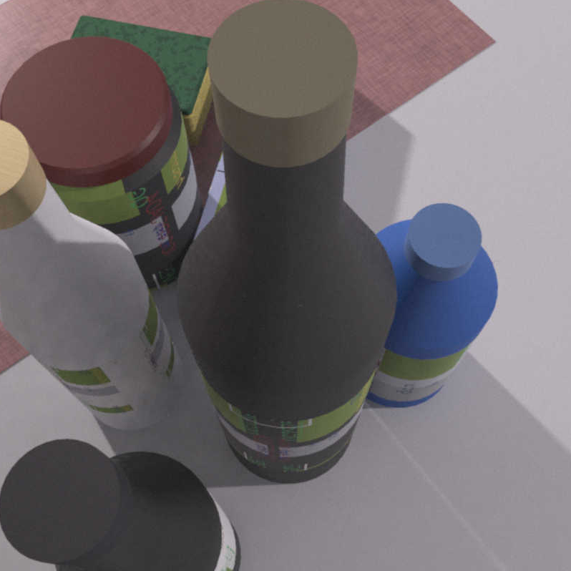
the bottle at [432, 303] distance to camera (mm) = 313
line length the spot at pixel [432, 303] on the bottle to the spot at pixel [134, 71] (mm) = 179
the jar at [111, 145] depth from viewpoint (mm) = 335
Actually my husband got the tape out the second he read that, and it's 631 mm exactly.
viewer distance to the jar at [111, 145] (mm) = 631
